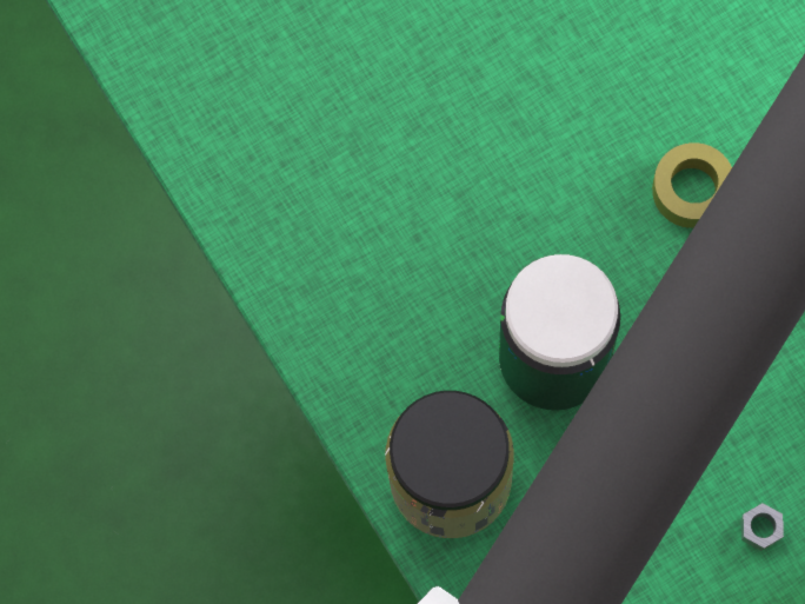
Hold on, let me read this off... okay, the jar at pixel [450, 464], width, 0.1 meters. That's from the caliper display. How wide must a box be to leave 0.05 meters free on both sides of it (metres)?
0.2

